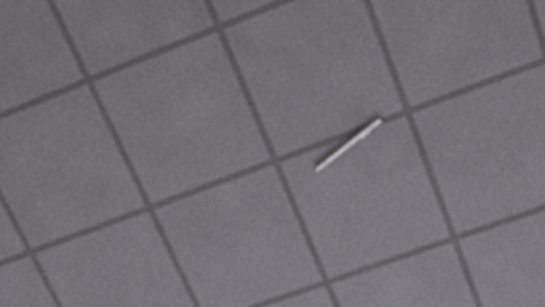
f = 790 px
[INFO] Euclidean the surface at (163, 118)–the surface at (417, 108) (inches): 4
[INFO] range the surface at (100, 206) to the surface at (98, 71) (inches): 2.2
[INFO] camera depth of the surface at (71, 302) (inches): 13.7
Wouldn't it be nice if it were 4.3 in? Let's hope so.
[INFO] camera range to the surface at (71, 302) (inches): 13.7
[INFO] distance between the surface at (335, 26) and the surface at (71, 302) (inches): 6.5
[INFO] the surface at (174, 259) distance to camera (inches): 13.3
